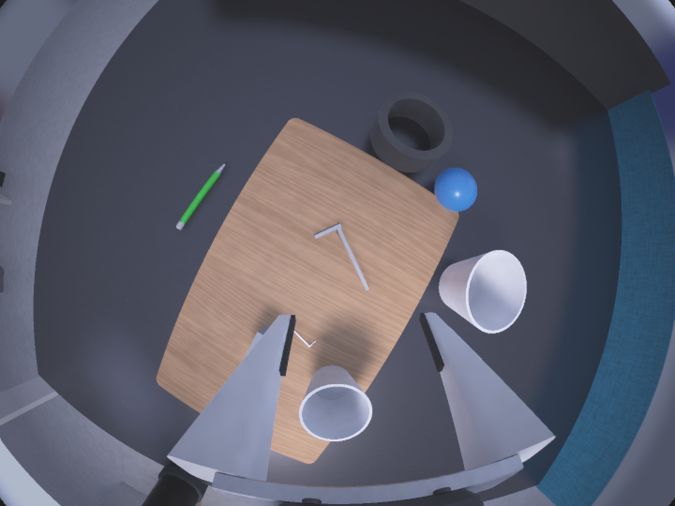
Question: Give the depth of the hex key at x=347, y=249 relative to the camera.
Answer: 30.9 cm

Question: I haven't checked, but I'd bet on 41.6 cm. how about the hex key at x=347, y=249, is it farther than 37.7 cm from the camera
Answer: no

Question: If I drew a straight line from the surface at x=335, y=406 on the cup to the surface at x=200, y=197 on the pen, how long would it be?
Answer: 31.8 cm

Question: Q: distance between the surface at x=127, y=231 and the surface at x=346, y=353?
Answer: 35.6 cm

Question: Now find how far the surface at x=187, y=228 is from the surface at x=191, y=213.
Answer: 2.1 cm

